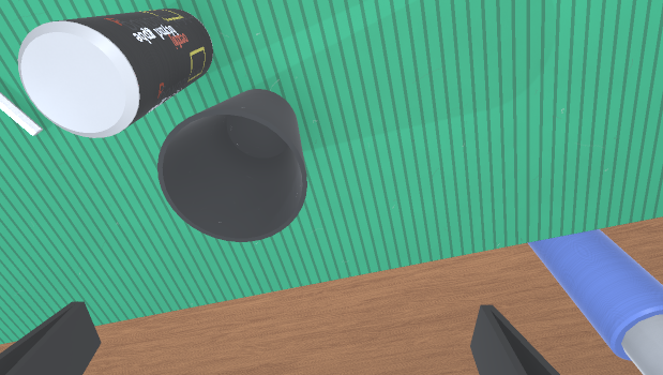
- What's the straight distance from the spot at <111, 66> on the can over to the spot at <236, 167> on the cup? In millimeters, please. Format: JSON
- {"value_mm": 145}
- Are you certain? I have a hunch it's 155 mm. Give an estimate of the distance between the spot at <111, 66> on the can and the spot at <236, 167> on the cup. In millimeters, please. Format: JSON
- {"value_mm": 145}
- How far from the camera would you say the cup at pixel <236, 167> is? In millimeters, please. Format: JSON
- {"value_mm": 302}
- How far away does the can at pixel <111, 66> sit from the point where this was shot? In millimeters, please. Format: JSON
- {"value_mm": 163}
